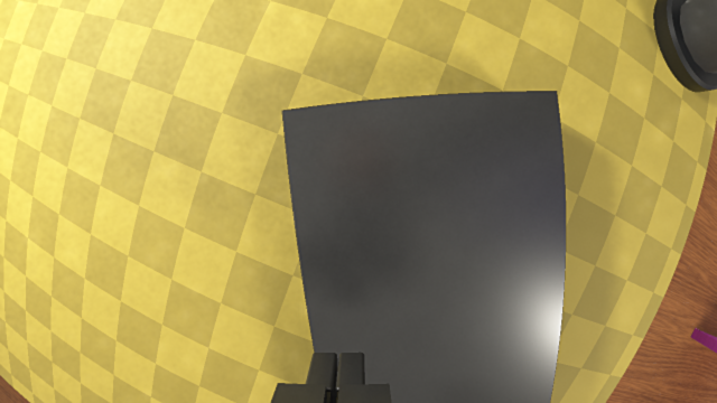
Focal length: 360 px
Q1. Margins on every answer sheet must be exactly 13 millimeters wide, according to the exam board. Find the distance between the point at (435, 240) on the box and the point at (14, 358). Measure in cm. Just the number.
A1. 43.7

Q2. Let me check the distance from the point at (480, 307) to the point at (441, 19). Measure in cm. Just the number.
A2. 16.7

